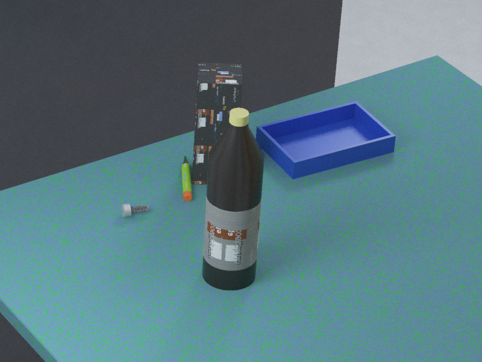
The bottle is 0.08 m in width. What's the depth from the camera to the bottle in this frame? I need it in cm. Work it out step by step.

True size ≈ 8.0 cm (from the question)
Edges: (206, 197), (260, 200)
Apparent size = √((260 - 206)² + (200 - 197)²) = 54 px
Focal length ≈ 1990 px
Distance from the camera = focal length · true size / apparent size = 1990 · 8.0 / 54 = 294.8 cm
